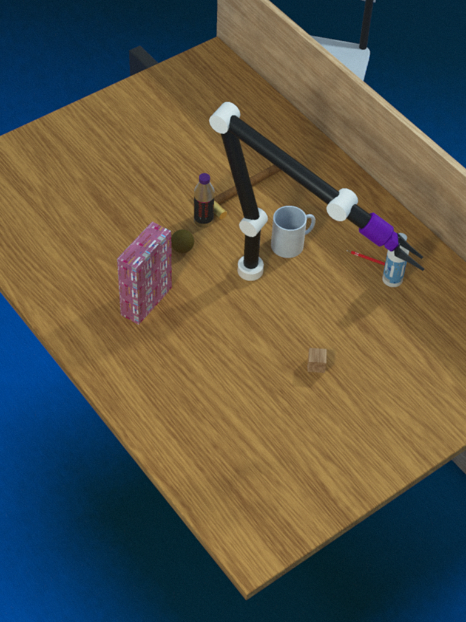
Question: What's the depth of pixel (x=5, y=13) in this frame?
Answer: around 527 cm

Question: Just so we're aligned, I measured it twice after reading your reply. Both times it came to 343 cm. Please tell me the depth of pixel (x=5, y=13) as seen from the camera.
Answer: 343 cm

